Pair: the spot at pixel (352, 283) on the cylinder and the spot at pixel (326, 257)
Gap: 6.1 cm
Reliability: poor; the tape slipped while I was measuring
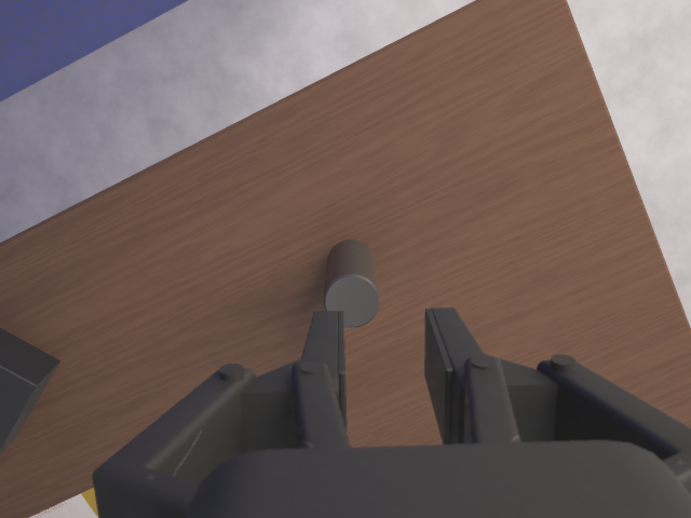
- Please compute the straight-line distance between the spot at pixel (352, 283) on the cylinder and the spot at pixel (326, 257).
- roughly 7.4 cm
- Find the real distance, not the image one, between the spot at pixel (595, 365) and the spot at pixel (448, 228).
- Close to 13.1 cm.
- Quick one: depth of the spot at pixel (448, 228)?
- 41 cm, roughly.
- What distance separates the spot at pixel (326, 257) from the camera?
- Roughly 41.5 cm from the viewpoint.
